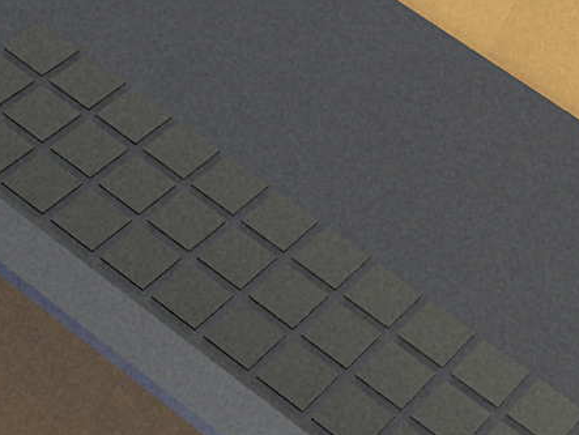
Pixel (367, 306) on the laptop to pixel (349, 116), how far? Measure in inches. approximately 2.9 inches
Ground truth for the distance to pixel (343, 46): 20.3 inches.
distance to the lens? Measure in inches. 20.3 inches
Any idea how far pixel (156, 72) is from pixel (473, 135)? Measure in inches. approximately 4 inches
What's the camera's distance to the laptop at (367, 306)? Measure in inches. approximately 17.6 inches
